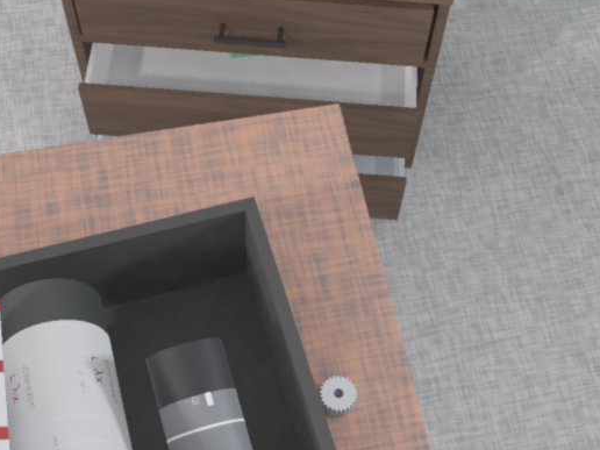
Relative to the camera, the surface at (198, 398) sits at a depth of 73 cm.
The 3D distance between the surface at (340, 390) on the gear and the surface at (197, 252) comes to 17.7 cm.
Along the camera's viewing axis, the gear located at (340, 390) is 88.9 cm out.
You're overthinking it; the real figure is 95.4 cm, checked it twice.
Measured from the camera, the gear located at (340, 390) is 95.4 cm away.
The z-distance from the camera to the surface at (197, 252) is 95.9 cm.
